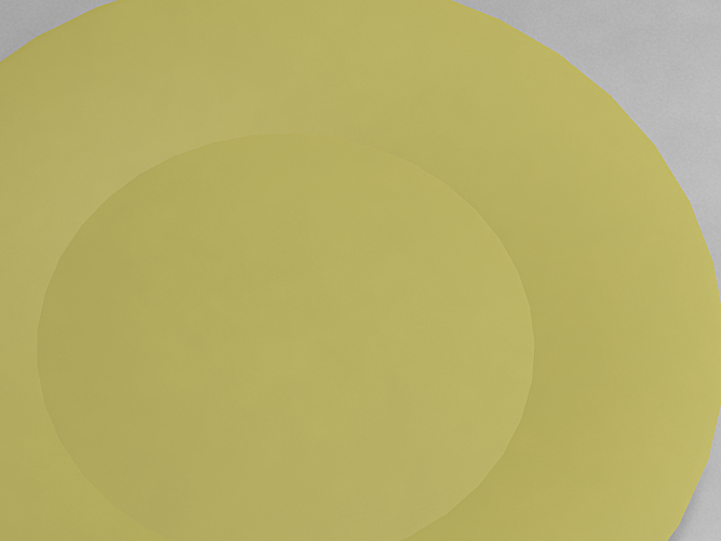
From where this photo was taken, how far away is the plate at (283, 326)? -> I'd say 64.8 cm.
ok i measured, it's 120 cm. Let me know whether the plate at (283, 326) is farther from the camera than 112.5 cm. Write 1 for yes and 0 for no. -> 1
